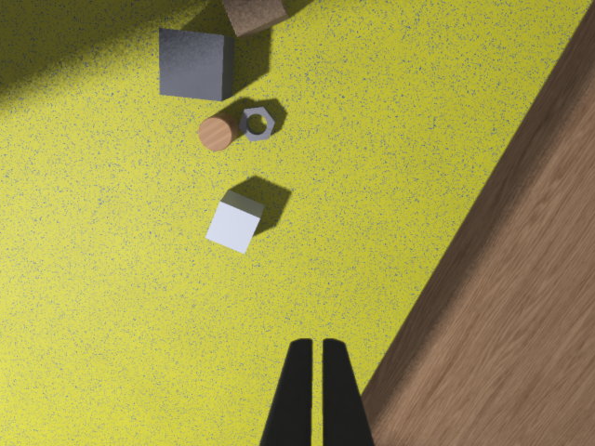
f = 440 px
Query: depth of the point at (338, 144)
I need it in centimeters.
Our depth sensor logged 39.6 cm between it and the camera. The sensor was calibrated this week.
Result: 39.6cm
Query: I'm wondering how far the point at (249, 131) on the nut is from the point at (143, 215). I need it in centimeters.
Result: roughly 13.5cm
